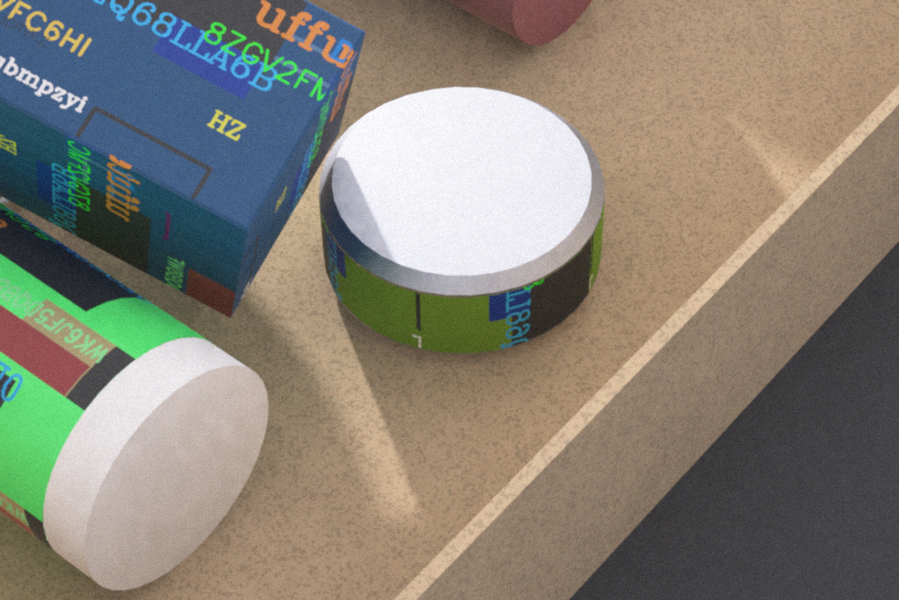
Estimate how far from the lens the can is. 0.65 meters
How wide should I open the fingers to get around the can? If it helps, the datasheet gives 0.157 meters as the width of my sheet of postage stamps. 0.082 meters
